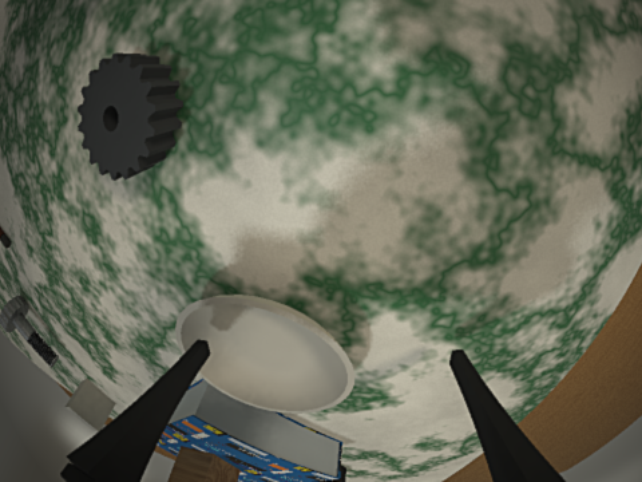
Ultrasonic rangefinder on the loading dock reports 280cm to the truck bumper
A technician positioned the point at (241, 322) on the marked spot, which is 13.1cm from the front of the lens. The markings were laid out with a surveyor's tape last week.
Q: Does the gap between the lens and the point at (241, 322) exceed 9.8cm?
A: yep
